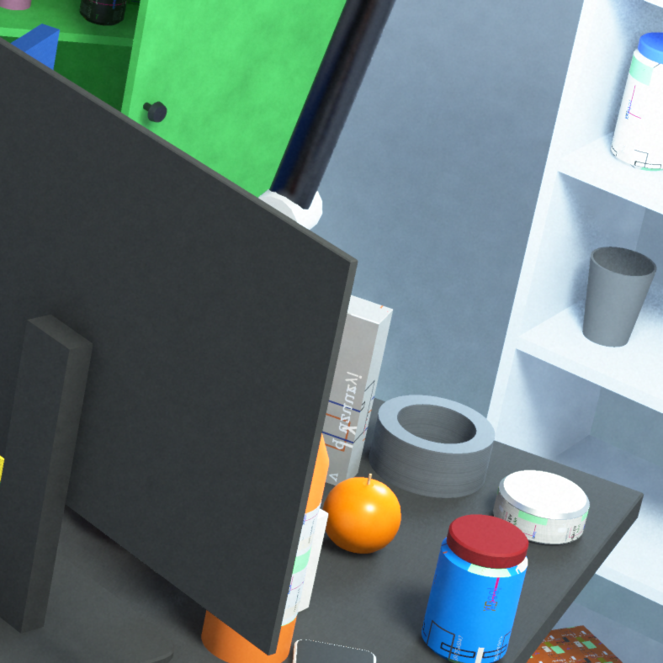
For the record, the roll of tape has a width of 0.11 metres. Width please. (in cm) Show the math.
Real span ≈ 11.0 cm, as given
There's nothing to calculate: the width is 11.0 cm.
